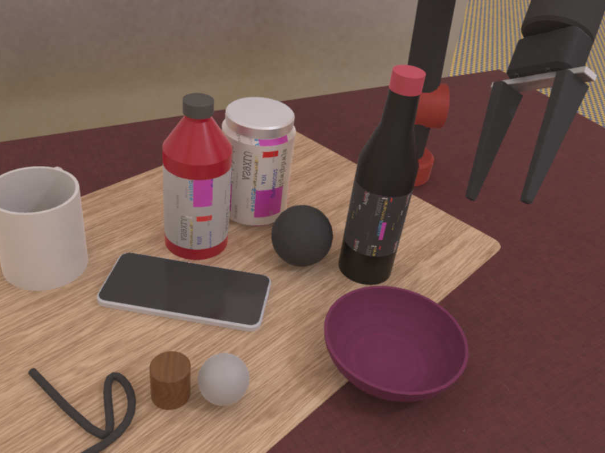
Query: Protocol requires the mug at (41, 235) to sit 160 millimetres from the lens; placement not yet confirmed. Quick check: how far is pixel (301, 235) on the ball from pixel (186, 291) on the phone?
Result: about 129 millimetres
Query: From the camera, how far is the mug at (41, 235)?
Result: about 565 millimetres
